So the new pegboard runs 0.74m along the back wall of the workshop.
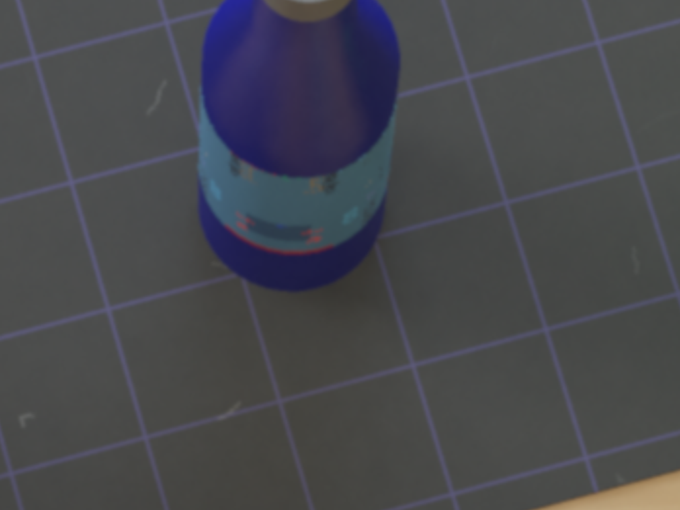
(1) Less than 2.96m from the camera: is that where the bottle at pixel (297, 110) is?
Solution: yep
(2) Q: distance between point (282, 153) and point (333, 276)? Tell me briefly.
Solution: The straight-line distance between point (282, 153) and point (333, 276) is 0.13m.
